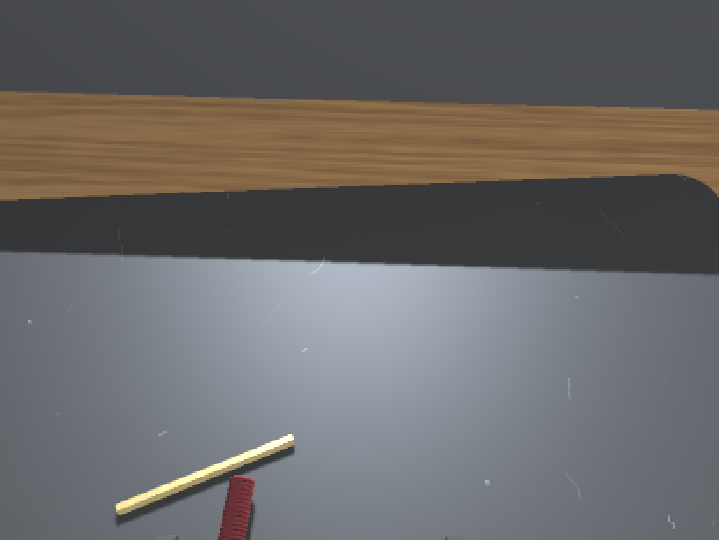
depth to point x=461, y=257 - 23.9 centimeters.
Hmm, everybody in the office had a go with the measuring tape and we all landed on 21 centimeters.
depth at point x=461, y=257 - 21 centimeters.
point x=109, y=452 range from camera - 15.9 centimeters.
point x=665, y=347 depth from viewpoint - 18.6 centimeters.
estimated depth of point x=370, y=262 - 20.8 centimeters.
